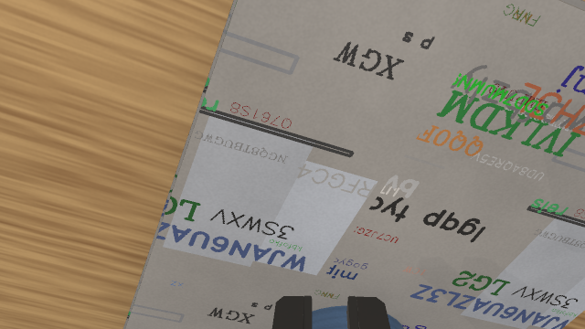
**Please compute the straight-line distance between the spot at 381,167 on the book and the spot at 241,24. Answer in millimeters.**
53 mm

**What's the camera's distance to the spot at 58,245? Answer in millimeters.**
172 mm

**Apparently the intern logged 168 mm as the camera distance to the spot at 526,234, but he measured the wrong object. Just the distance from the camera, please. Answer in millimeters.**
159 mm

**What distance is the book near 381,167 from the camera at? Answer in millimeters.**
141 mm

